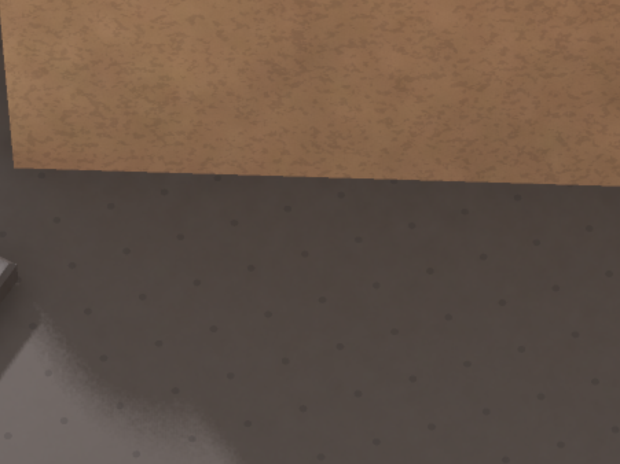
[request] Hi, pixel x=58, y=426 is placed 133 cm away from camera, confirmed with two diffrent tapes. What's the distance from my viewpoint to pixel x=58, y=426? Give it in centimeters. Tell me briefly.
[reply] 133 cm, going by the figure you gave.
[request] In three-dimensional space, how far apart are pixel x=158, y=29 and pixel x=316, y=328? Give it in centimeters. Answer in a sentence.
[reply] I get 12 cm.
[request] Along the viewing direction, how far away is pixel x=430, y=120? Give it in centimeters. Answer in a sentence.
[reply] It's 136 cm away.
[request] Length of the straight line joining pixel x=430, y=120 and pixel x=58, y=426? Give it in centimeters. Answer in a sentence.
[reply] I get 17 cm.
